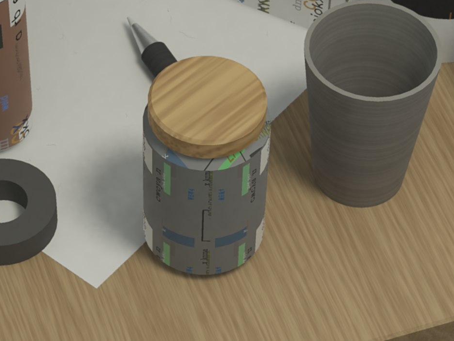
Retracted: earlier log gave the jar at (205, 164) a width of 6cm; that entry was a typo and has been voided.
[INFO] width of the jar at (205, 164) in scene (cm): 7
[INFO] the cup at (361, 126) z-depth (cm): 113
